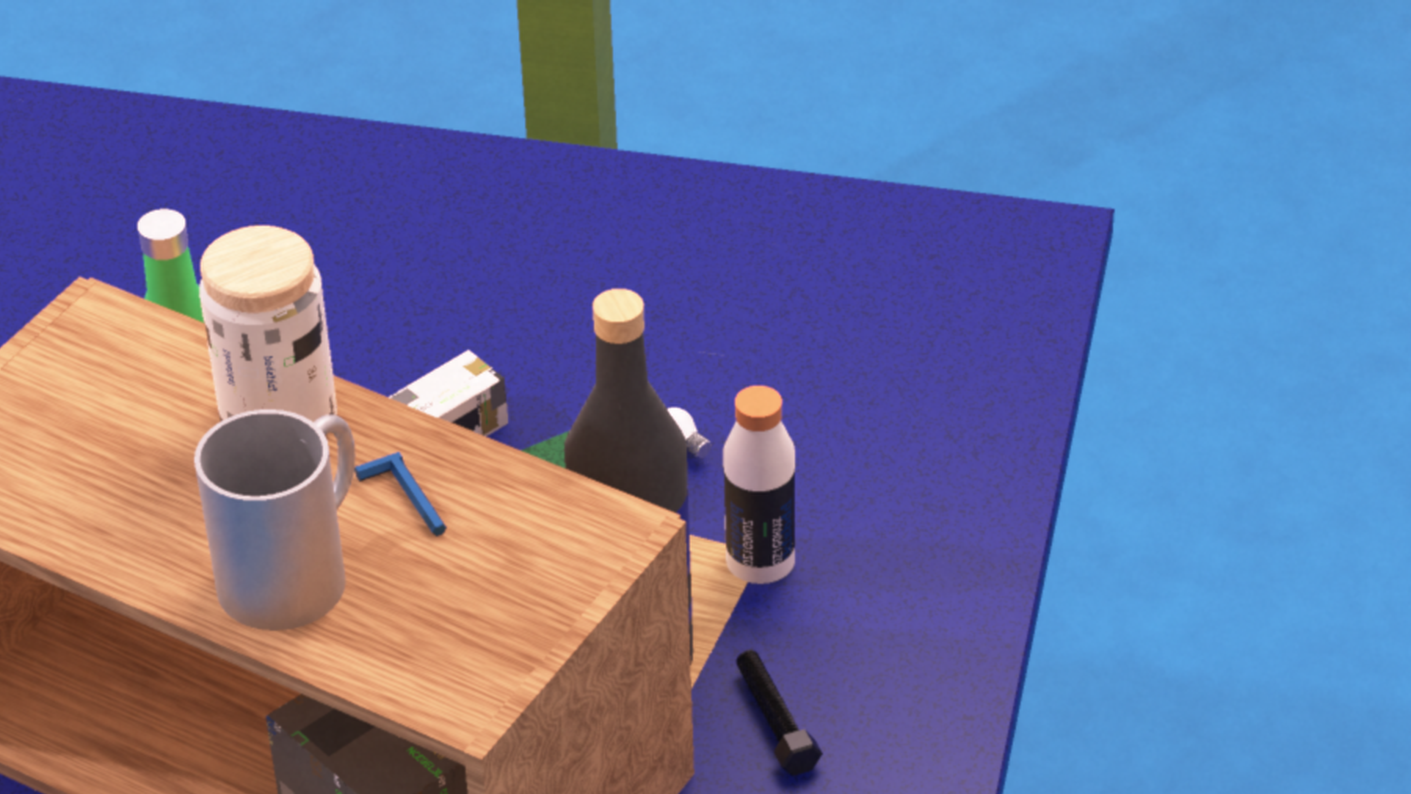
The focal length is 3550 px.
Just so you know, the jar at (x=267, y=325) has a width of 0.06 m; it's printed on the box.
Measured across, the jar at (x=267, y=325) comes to 0.06 m.
